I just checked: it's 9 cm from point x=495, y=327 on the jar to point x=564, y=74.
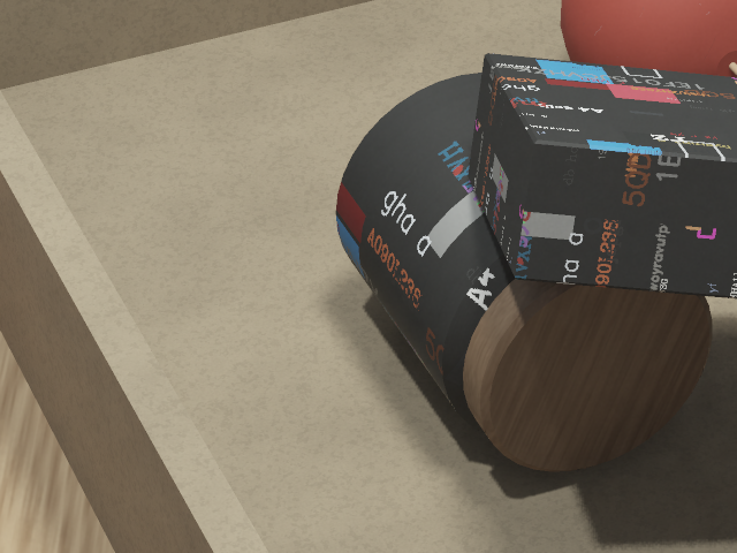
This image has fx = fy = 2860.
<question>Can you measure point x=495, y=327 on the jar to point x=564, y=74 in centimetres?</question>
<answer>9 cm</answer>
